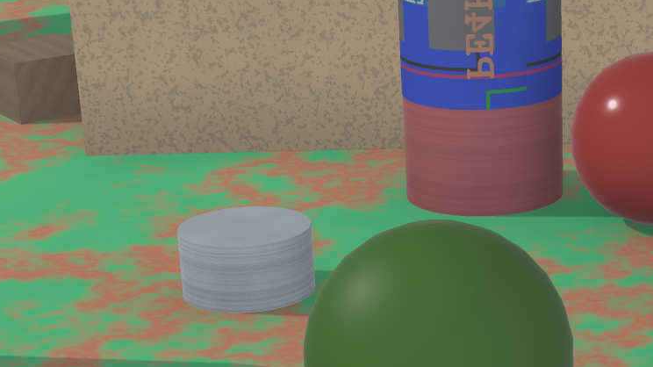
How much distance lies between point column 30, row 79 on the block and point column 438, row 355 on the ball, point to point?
45.7 cm
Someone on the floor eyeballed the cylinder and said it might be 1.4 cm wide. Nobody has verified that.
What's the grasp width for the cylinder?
4.2 cm
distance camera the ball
41.5 cm
